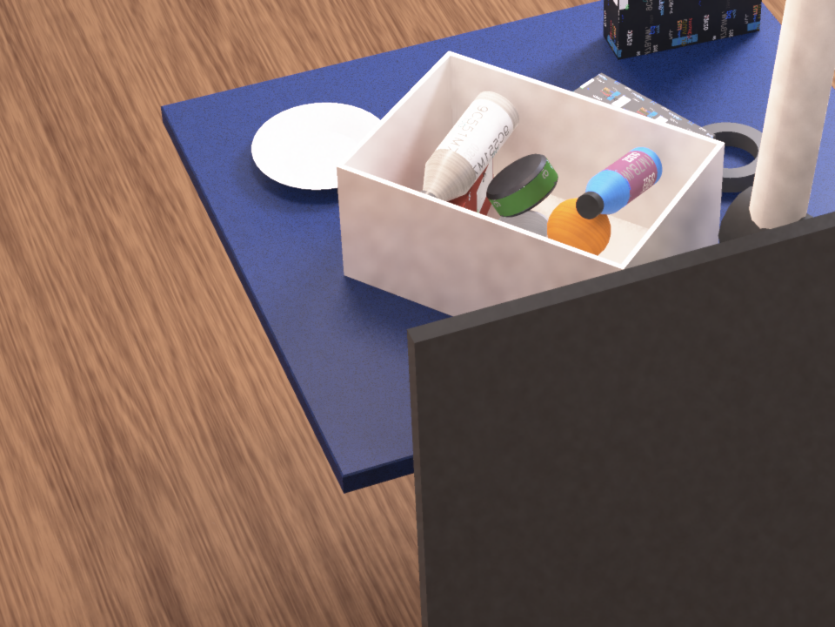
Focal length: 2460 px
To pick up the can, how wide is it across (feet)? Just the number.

0.3

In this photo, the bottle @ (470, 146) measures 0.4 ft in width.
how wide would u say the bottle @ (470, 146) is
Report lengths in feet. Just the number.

0.4

